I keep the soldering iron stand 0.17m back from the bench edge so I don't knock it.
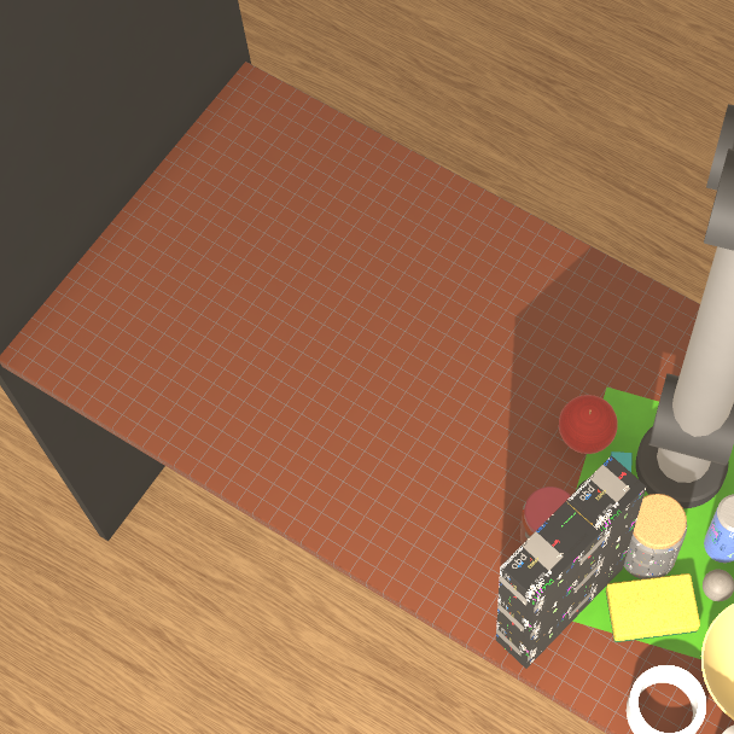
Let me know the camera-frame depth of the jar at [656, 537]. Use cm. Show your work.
Real size ~ 6.1 cm
Opposite edges: (634, 531), (681, 544)
Apparent size = sqrt((681 - 634)**2 + (544 - 531)**2) = 49 px
Focal length ~ 1570 px
Depth = focal length * real size / apparent size = 1570 * 6.1 / 49 = 195.4 cm
